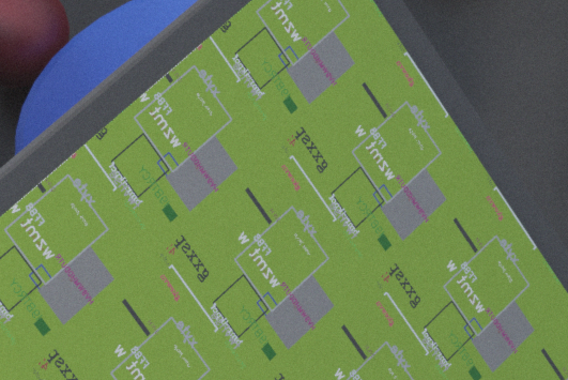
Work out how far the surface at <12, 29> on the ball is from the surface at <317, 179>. 24.6 centimeters
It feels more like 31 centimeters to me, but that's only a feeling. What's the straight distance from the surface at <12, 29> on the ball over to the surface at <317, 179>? 24.6 centimeters
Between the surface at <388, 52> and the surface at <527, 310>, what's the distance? 9.4 centimeters
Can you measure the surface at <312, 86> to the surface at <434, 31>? 22.9 centimeters
